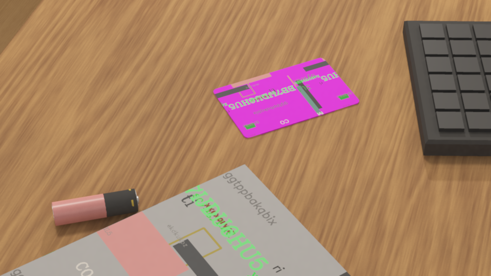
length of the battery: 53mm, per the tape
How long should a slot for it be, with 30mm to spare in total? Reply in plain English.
That comes to 83mm.

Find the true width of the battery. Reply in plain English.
Width-wise, the battery comes in at 15mm.

